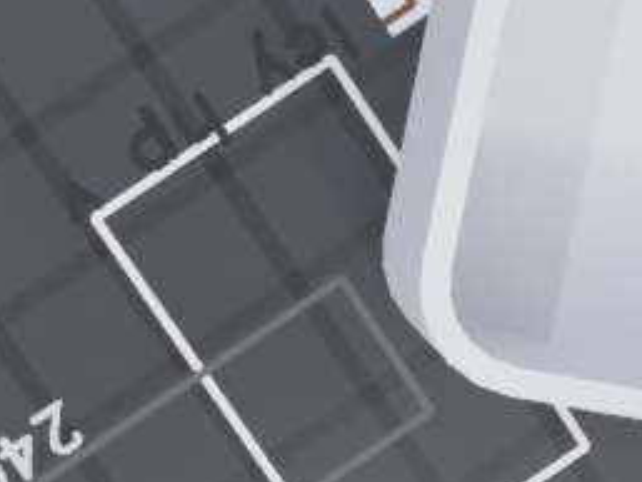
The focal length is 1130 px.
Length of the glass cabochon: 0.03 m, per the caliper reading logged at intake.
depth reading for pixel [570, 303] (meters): 0.266
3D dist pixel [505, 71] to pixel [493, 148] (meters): 0.018
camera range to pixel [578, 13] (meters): 0.255
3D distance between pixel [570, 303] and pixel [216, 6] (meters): 0.105
